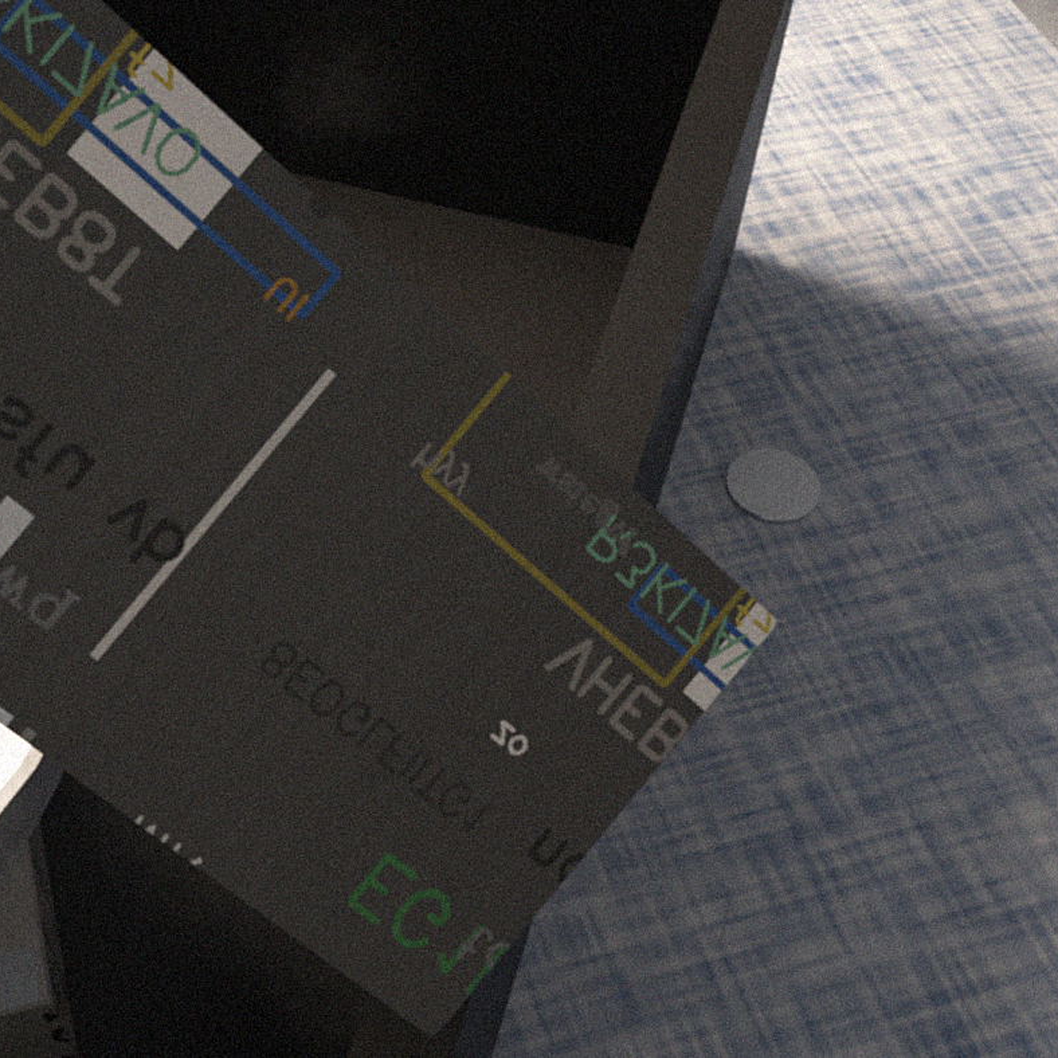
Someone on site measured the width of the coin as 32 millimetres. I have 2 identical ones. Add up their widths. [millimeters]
64 millimetres

